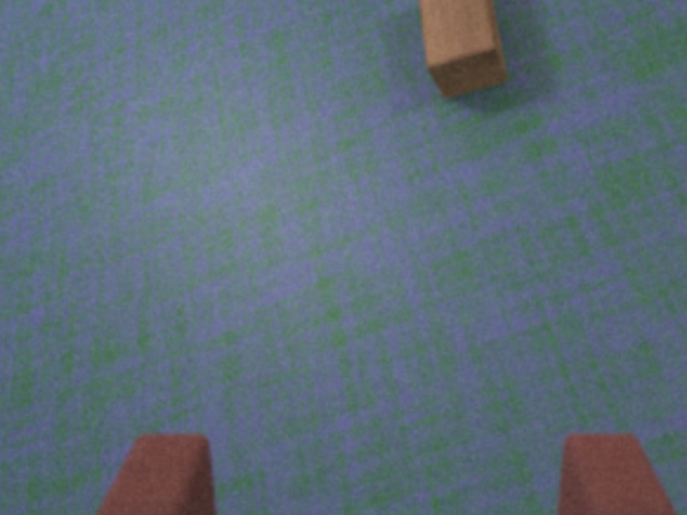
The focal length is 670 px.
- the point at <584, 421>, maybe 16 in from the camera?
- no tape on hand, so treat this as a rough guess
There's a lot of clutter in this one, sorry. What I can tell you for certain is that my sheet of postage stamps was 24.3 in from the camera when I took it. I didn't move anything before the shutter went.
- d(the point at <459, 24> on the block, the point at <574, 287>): 5.1 in
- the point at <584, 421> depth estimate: 9.7 in
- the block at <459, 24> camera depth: 11.5 in
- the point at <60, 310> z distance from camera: 14.8 in
